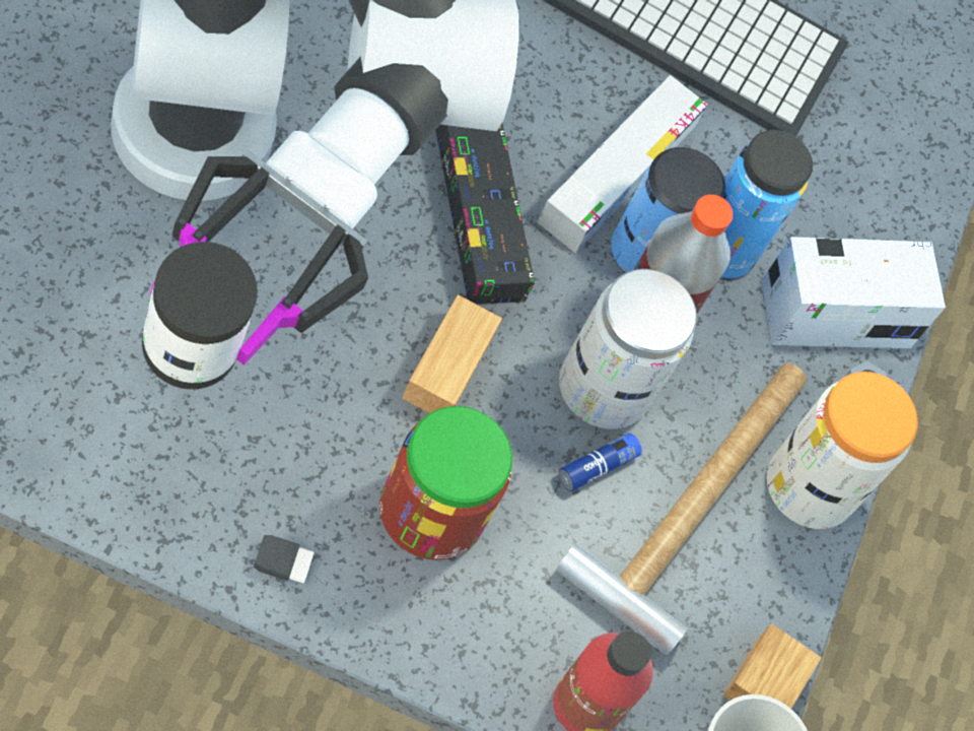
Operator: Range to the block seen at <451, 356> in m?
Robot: 1.78 m from the camera.
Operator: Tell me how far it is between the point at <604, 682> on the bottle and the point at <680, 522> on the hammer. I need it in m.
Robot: Approximately 0.2 m.
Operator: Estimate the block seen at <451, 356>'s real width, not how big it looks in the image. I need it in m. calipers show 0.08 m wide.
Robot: 0.08 m wide.
